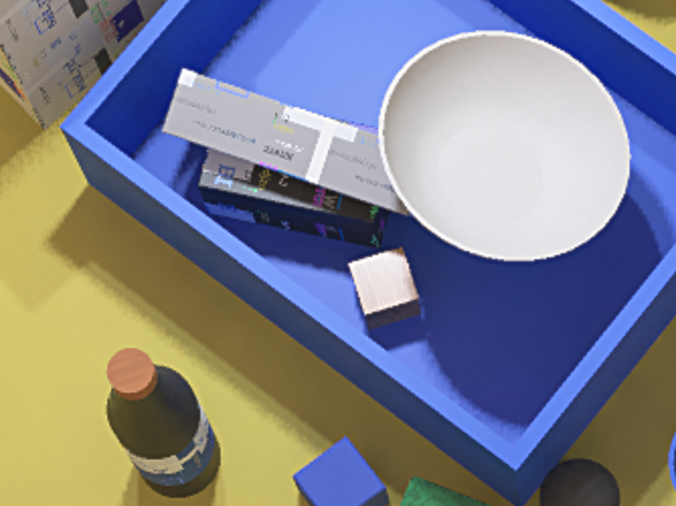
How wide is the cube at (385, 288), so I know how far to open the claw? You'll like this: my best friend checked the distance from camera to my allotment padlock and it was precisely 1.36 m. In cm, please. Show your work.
Depth ≈ 209.5 cm
Edge pixels: (358, 297), (412, 279)
Size in pixels = √((412 - 358)² + (297 - 279)²) = 57 px
Focal length ≈ 2970 px
Real size = depth · size in pixels / focal length = 209.5 · 57 / 2970 = 4.0 cm
